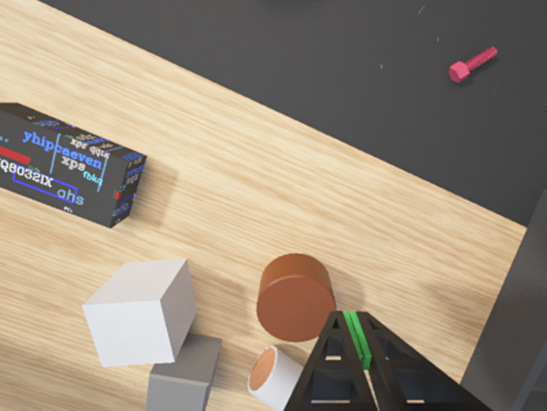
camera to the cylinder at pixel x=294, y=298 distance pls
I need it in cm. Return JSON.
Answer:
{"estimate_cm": 18.3}
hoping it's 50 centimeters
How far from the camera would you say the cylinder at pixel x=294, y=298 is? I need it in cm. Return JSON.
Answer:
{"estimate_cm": 18.3}
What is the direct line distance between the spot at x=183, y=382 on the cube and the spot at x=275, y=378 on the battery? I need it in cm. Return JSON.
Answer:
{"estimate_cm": 6.1}
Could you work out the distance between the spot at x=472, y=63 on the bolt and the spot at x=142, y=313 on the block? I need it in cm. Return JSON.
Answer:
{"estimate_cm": 23.8}
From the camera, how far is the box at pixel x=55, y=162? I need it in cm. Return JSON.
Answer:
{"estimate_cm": 16.7}
